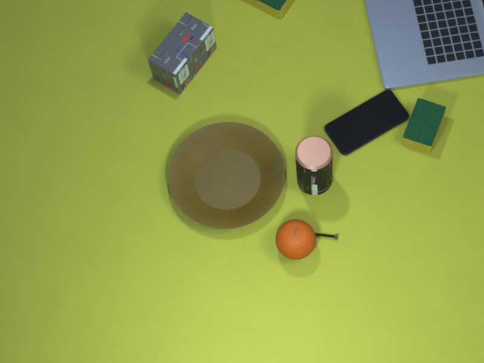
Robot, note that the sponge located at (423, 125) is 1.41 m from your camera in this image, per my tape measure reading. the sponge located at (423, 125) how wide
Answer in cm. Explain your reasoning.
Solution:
Depth = 141.0 cm, as given
Opposite edges: (409, 120), (438, 131)
Span in pixels = sqrt((438 - 409)^2 + (131 - 120)^2) = 31 px
Focal length: about 1040 px
Actual span = depth * span in pixels / focal length = 141.0 * 31 / 1040 = 4.2 cm
